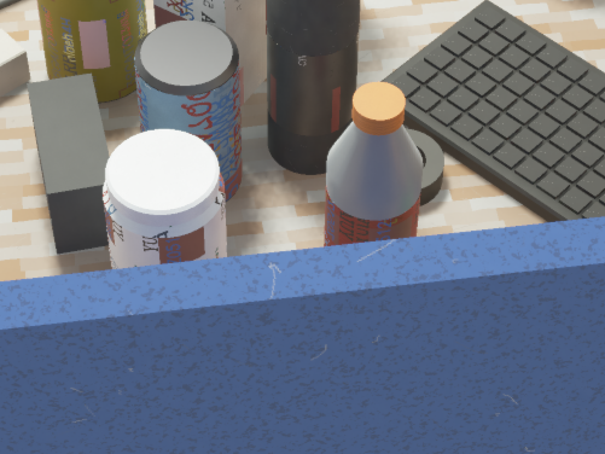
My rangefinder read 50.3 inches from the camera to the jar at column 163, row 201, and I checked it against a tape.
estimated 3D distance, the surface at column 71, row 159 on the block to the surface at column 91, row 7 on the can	5.4 inches
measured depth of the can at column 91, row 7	56.9 inches
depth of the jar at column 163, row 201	50.3 inches
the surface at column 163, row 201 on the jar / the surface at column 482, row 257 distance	22.2 inches
